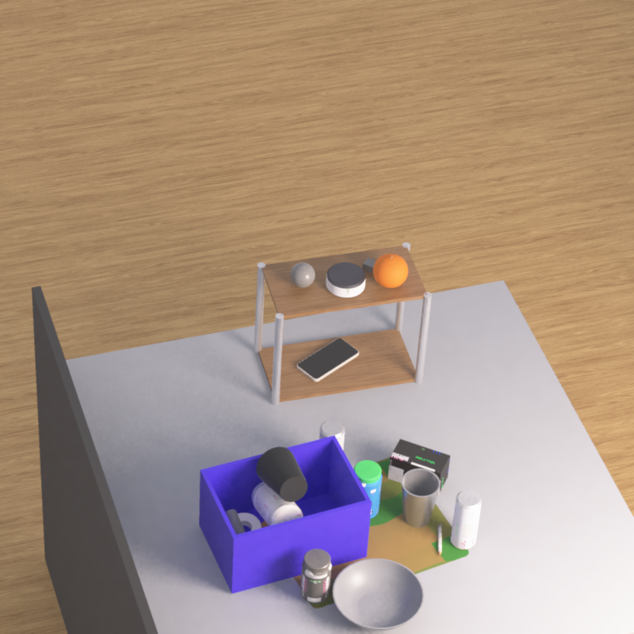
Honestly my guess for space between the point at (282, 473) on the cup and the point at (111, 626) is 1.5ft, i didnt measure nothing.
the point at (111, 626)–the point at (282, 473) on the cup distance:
1.6ft
